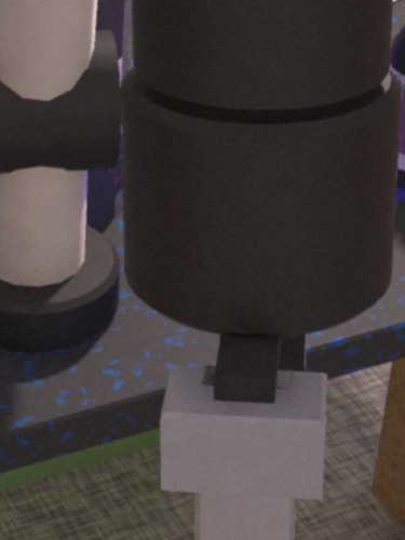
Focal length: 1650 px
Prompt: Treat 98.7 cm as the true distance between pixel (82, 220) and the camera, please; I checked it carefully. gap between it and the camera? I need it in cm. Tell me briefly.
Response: 98.7 cm from the camera.

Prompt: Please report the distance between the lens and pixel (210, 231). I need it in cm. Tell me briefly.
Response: 34.7 cm.

